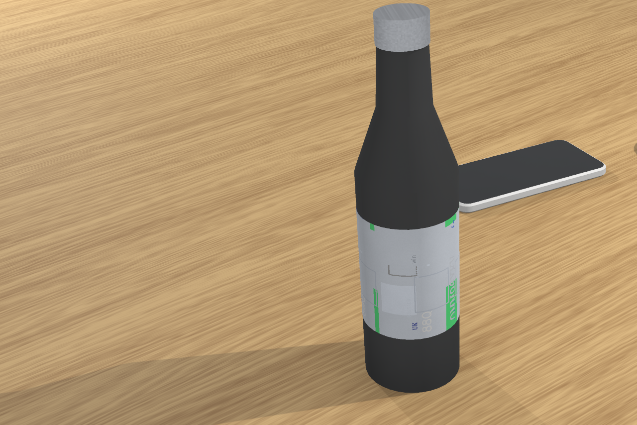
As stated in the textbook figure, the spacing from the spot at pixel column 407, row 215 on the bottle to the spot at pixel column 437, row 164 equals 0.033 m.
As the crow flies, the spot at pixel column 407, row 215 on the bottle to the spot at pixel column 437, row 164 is 0.033 m.
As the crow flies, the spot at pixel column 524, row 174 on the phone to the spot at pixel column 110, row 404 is 0.41 m.
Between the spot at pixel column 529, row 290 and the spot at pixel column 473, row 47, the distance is 0.521 m.
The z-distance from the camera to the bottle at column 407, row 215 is 0.565 m.
